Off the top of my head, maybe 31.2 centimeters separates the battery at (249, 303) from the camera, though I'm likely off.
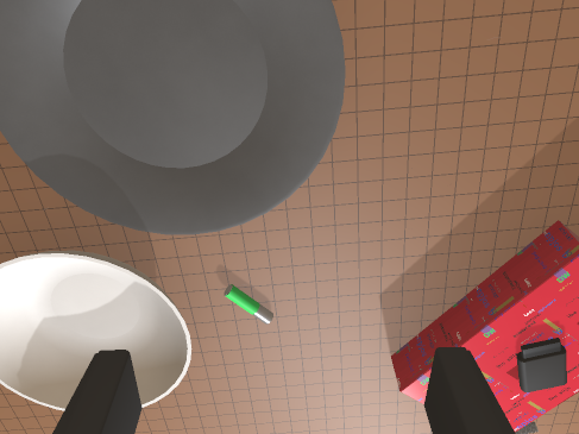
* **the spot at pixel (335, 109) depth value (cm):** 29.3
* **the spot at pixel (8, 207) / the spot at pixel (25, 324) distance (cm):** 10
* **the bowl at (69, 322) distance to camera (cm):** 39.7
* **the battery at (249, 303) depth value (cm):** 38.3
